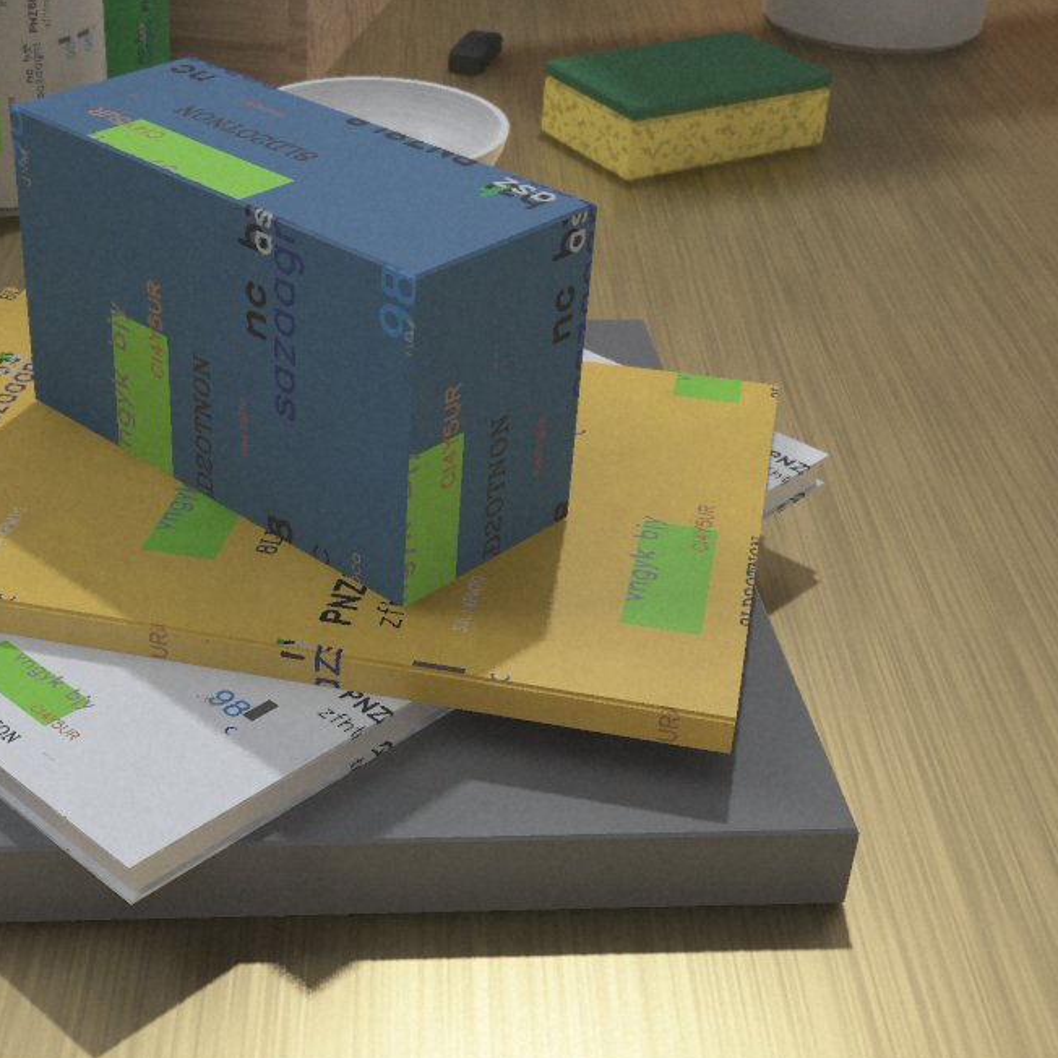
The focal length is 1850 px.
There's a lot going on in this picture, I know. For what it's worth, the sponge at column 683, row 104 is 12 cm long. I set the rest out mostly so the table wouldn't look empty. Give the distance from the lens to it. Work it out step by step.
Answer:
Actual size = 12.0 cm (given)
Edges: (542, 127), (829, 82)
Size in the image = √((829 − 542)² + (127 − 82)²) = 291 px
Depth = focal length × actual size ÷ size in the image = 1850 × 12.0 ÷ 291 = 76.3 cm
